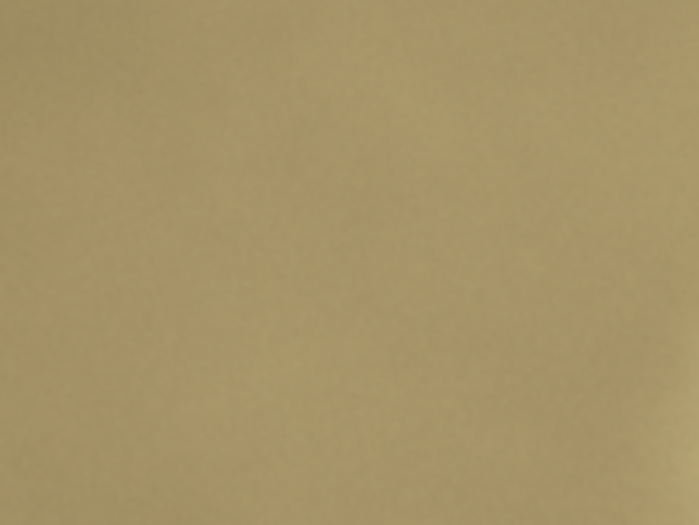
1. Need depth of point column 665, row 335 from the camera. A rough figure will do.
0.11 m
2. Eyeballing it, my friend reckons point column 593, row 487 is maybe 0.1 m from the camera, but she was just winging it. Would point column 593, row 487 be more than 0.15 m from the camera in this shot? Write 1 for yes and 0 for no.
0
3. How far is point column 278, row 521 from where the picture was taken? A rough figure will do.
0.1 m
